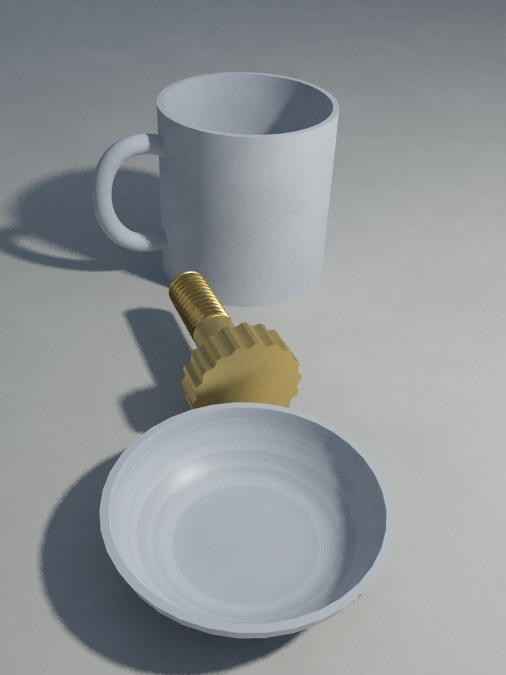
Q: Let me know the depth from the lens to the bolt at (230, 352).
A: 30.1 centimeters
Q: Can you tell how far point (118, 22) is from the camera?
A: 82.8 centimeters
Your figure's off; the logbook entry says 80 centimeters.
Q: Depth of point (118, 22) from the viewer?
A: 80 centimeters
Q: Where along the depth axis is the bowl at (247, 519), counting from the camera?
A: 27.7 centimeters
